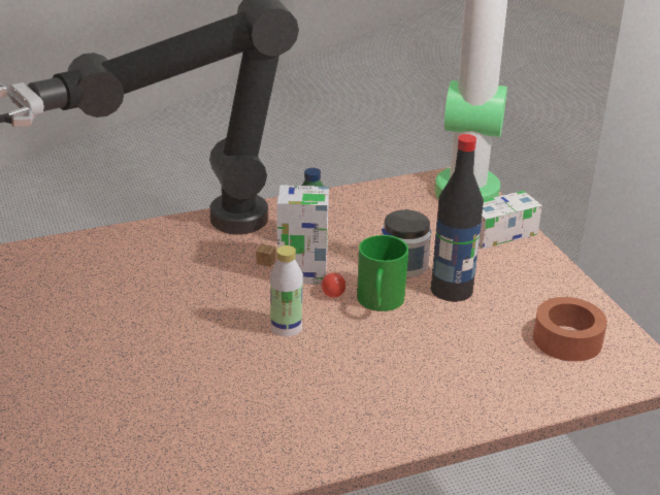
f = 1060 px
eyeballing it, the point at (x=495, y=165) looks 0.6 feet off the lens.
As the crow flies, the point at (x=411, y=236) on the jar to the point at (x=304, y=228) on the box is 0.6 feet.
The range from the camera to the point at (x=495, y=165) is 13.4 feet.
